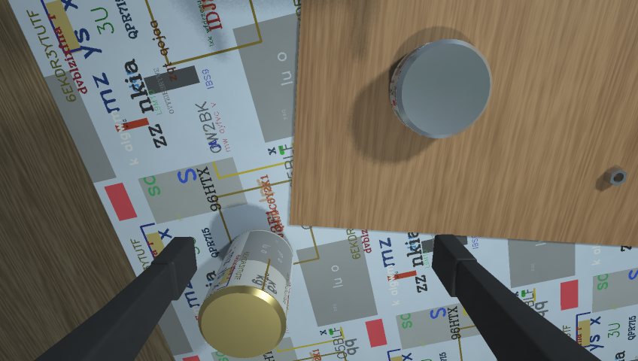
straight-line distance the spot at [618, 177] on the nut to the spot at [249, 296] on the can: 39.2 centimeters
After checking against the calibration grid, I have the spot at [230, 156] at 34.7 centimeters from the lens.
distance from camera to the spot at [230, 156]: 34.7 centimeters
